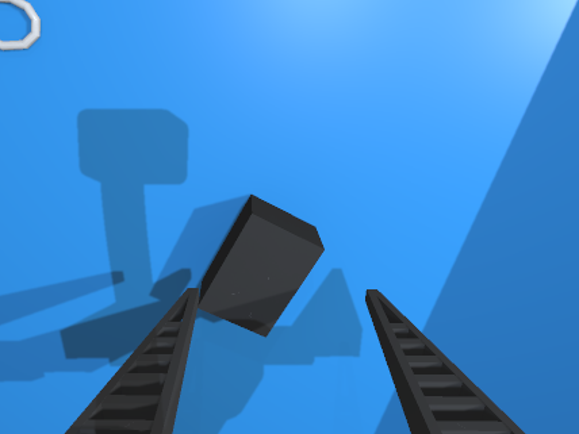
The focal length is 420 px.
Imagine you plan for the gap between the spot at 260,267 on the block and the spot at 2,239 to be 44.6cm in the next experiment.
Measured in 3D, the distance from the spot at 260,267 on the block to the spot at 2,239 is 12.2cm.
